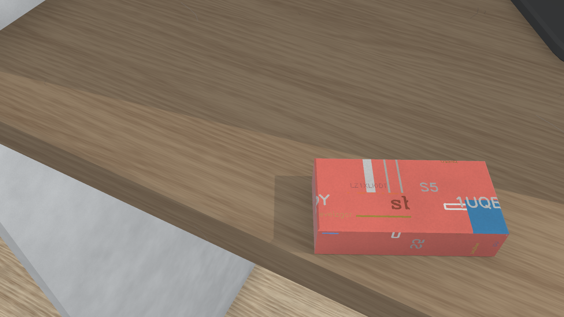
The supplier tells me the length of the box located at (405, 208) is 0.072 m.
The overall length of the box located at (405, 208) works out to 0.072 m.
